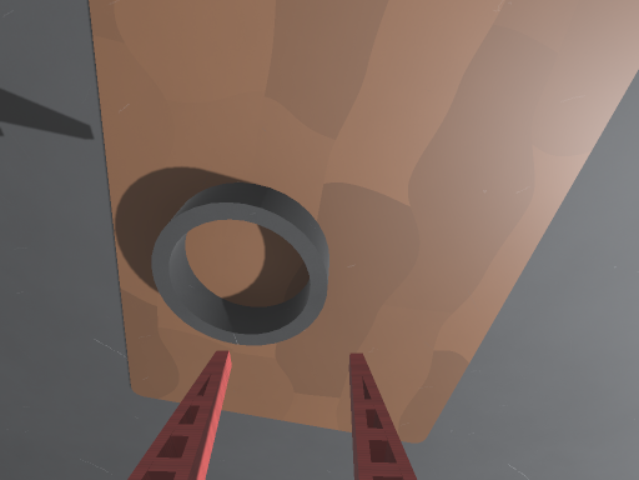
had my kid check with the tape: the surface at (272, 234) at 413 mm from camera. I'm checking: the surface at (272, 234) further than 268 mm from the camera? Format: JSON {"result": true}
